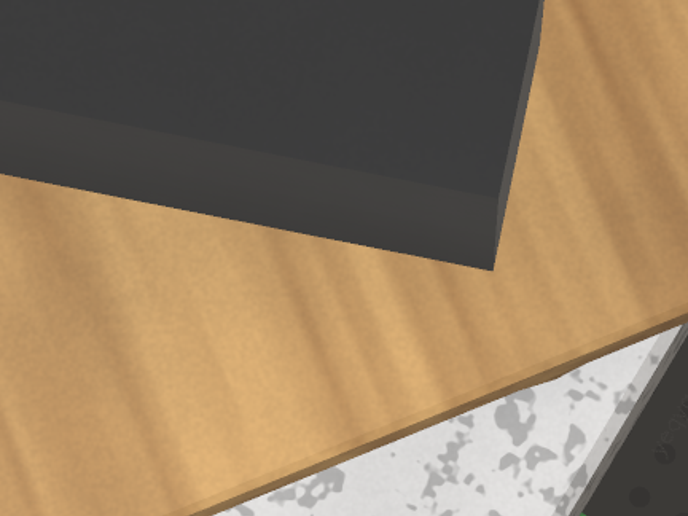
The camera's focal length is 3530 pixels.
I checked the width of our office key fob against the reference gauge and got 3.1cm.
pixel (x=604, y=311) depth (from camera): 43.5cm
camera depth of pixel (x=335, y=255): 43.8cm
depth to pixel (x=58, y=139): 41.9cm
